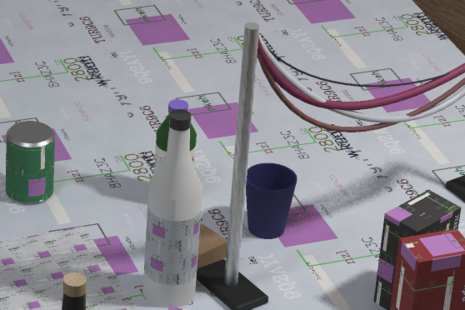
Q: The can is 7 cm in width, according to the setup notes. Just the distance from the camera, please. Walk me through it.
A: Real size = 7.0 cm (given)
Edge pixels: (6, 162), (53, 162)
Apparent size = 53 - 6 = 47 px
Focal length: about 2110 px
Distance = focal length * real size / apparent size = 2110 * 7.0 / 47 = 314.3 cm
